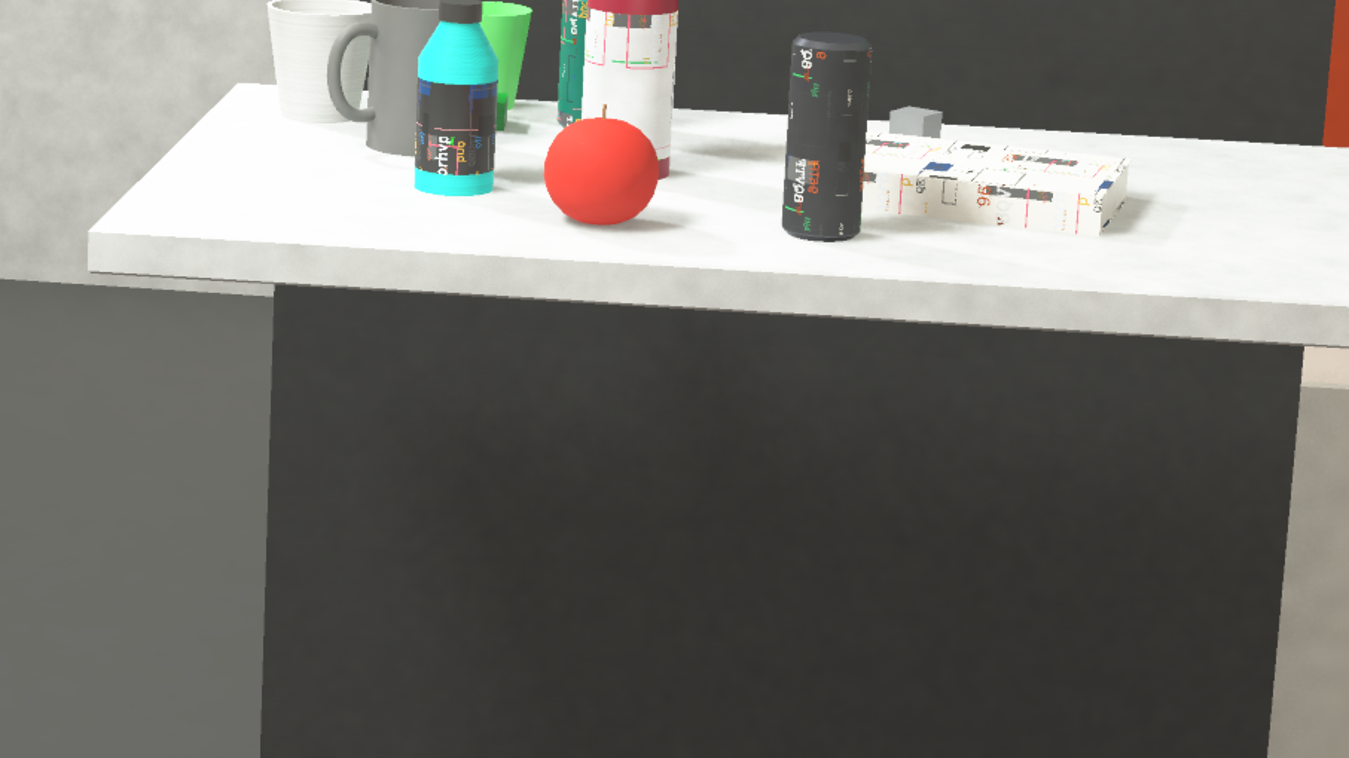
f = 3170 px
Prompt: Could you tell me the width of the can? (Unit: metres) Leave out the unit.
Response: 0.05

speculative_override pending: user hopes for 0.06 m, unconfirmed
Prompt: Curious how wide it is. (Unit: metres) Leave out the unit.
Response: 0.05

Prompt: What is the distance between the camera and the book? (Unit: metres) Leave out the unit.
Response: 2.18

